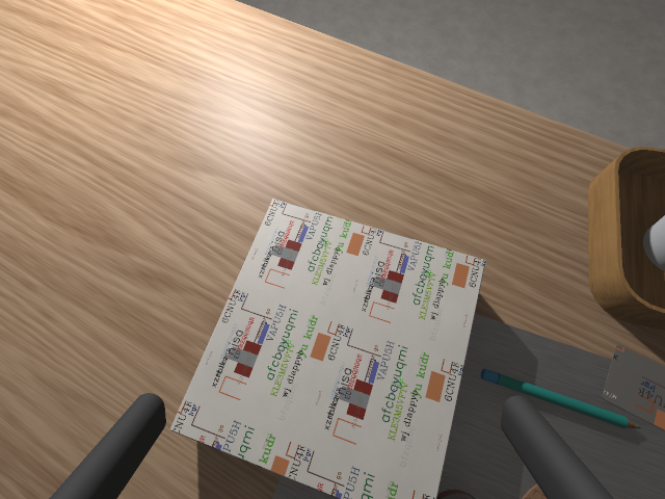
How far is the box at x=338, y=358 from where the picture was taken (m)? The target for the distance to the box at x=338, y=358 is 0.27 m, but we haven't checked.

roughly 0.303 m

